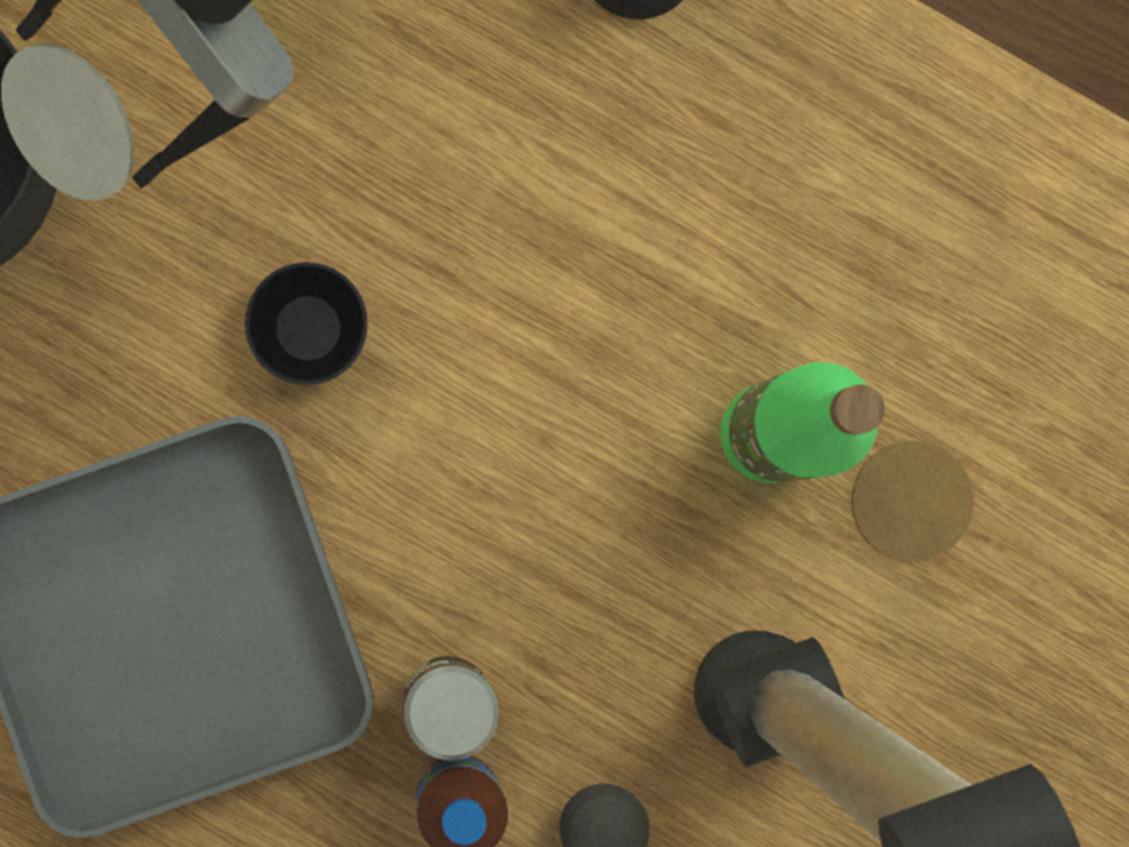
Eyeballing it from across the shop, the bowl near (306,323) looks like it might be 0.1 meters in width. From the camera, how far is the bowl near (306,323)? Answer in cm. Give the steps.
Actual span ≈ 8.9 cm
Edges: (263, 280), (348, 366)
Apparent span = √((348 − 263)² + (366 − 280)²) = 121 px
Focal length ≈ 2070 px
Depth = focal length × actual span / apparent span = 2070 × 8.9 / 121 = 152.3 cm
